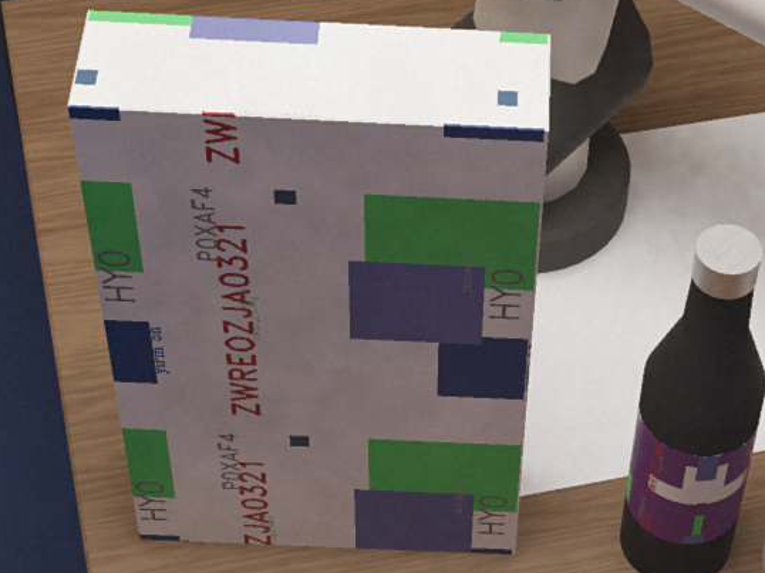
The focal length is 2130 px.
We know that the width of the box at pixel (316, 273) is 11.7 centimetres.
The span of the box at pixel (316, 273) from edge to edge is 11.7 centimetres.
